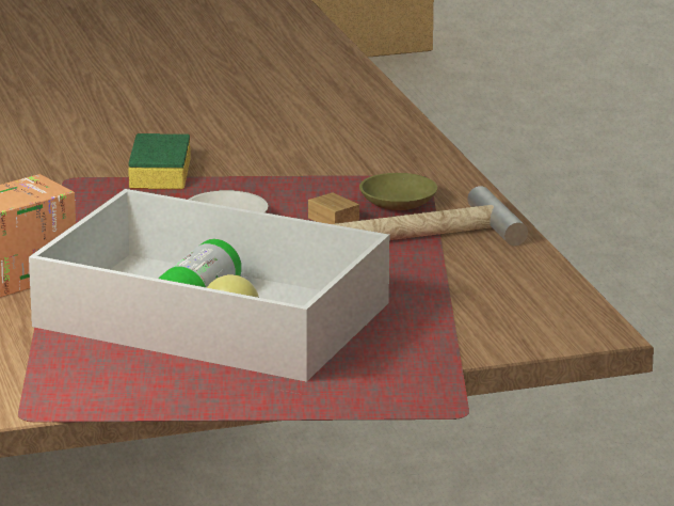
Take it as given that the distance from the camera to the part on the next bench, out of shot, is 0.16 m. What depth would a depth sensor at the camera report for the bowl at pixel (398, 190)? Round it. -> about 2.9 m
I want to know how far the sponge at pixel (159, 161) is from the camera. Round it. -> about 2.9 m
